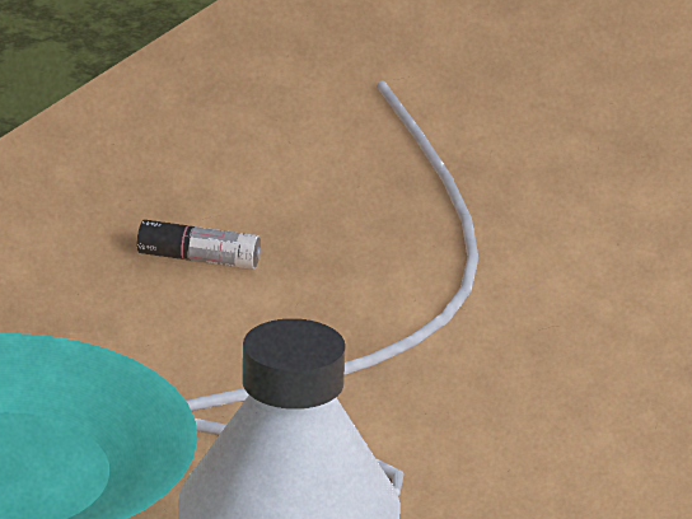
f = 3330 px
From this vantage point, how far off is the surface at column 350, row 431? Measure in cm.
Depth: 98 cm.

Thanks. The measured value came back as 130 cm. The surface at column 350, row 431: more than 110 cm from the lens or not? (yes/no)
yes

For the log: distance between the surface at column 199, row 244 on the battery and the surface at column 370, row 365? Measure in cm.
I get 14 cm.

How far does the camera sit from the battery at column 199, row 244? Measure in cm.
The depth is 182 cm.

